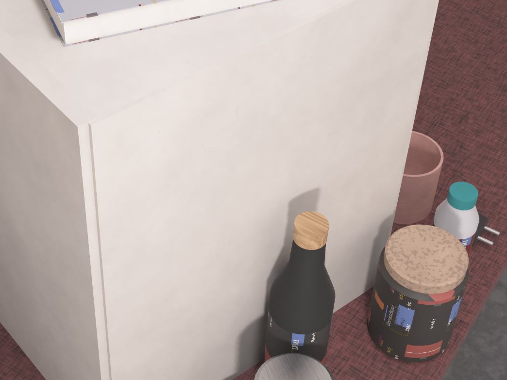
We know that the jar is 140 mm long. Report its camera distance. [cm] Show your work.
Real size = 14.0 cm (your figure)
Opposite edges: (397, 358), (436, 226)
Size in the image = √((436 − 397)² + (358 − 226)²) = 138 px
Focal length ≈ 1020 px
Distance from the camera = focal length × real size / size in the image = 1020 × 14.0 / 138 = 103.5 cm
